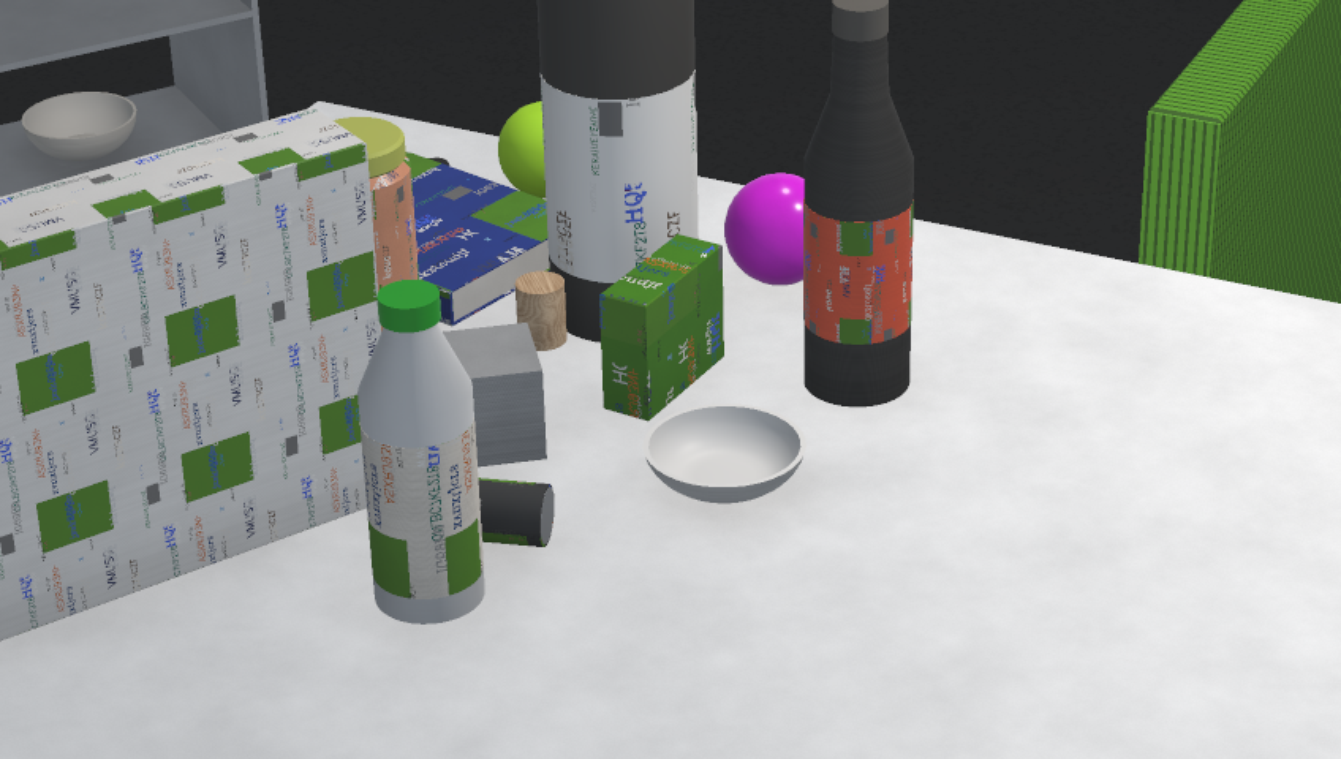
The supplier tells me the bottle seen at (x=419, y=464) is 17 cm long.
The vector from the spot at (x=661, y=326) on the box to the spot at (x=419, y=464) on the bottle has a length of 23 cm.
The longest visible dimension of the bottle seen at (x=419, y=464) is 17 cm.
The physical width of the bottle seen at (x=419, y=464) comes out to 5 cm.
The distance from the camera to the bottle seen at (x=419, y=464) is 141 cm.
